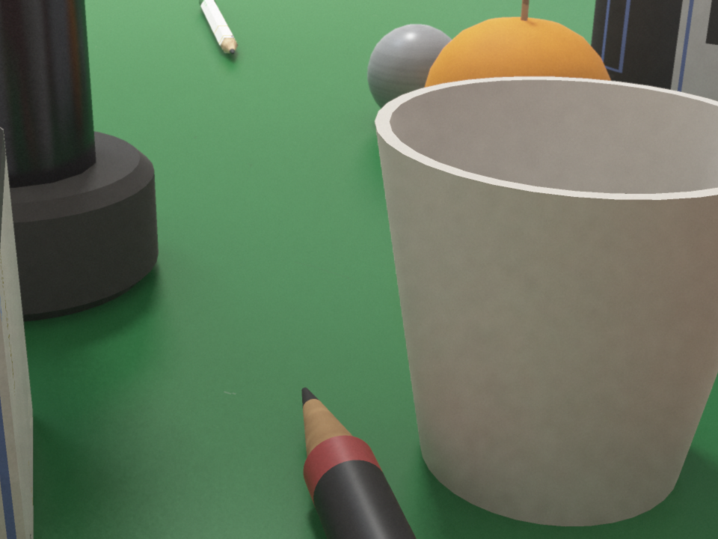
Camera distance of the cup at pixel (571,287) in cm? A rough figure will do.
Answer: 21
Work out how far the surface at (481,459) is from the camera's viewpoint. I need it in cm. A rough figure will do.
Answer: 24
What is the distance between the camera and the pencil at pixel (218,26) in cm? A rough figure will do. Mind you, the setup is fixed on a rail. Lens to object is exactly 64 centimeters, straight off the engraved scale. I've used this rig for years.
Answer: 64
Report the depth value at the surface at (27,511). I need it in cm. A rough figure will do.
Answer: 22
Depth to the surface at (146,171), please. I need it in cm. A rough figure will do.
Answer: 34
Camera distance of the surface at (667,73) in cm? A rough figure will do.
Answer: 45
